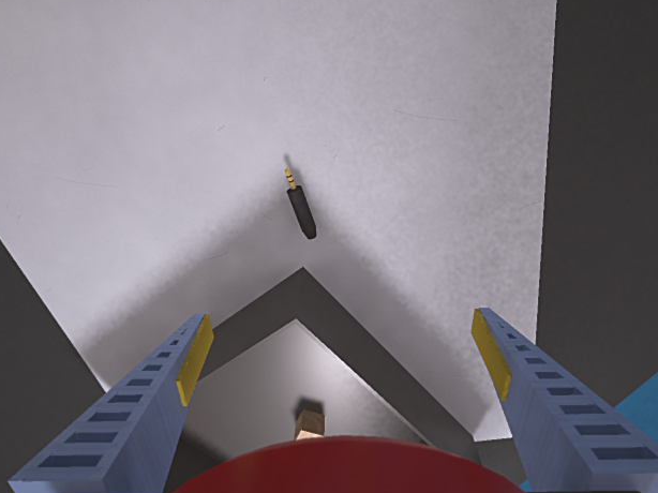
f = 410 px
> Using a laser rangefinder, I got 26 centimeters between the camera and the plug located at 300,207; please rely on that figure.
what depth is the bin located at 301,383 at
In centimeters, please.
35.2
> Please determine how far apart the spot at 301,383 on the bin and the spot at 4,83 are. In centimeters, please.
29.2
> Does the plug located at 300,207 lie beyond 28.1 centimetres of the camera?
Nope.
